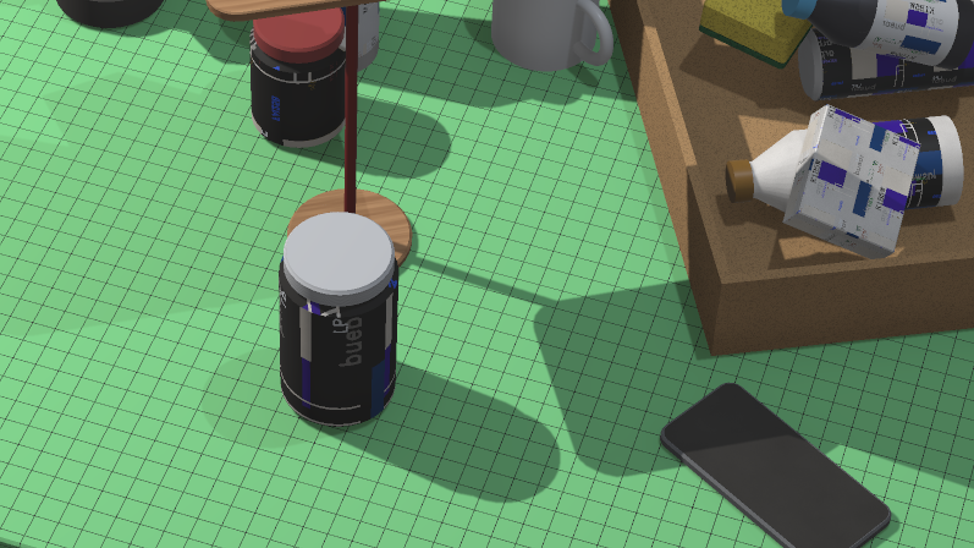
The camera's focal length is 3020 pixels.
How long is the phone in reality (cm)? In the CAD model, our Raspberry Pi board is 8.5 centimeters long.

It measures roughly 15 cm.

